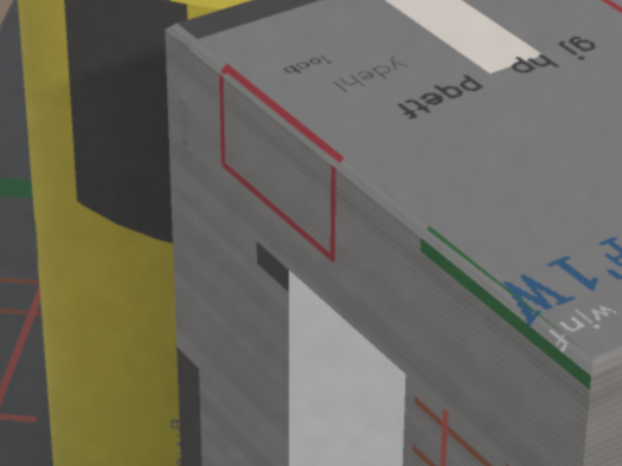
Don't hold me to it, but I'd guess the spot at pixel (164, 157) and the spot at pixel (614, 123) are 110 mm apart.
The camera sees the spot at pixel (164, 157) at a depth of 319 mm.
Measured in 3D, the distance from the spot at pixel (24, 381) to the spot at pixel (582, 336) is 274 mm.
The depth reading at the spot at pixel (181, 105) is 203 mm.
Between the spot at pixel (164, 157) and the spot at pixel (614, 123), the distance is 140 mm.
